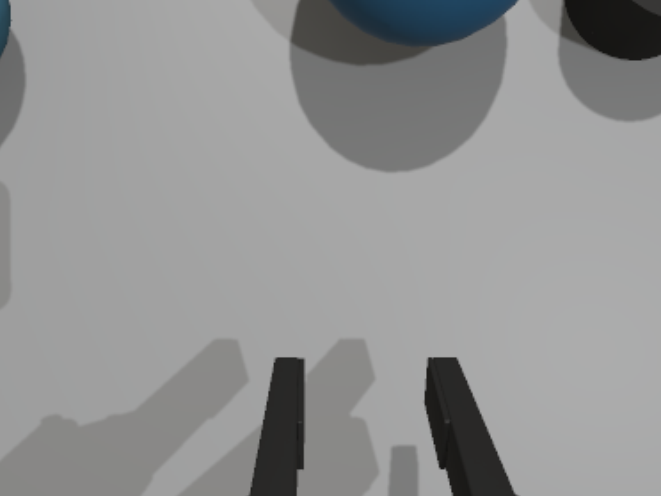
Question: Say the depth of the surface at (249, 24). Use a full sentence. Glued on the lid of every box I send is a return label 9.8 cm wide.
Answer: The range from the camera to the surface at (249, 24) is 18.2 cm.

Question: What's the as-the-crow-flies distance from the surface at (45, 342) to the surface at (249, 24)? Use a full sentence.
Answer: Going straight from the surface at (45, 342) to the surface at (249, 24) covers 9.9 cm.

